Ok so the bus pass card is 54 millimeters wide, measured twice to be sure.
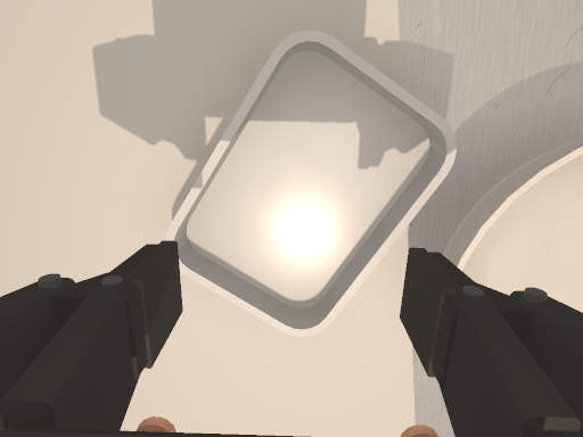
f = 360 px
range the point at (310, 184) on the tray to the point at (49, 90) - 157 millimeters
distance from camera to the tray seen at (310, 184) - 213 millimeters
